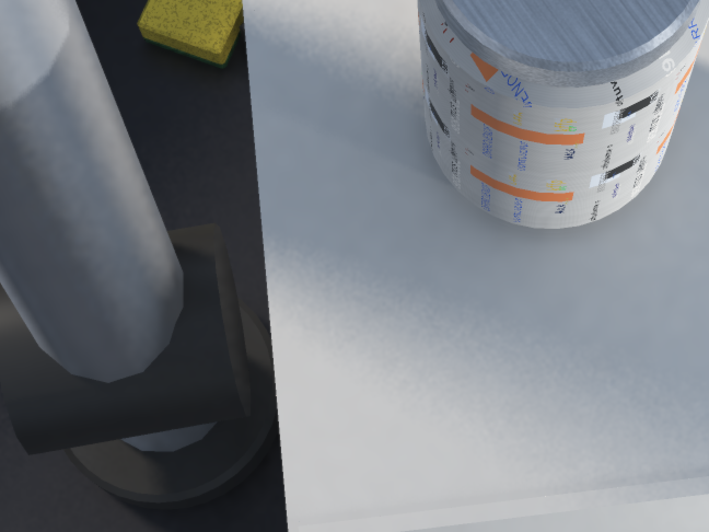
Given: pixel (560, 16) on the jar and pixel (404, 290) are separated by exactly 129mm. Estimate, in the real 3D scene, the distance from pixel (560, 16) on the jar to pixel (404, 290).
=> 129mm.
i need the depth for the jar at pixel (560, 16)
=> 387mm.
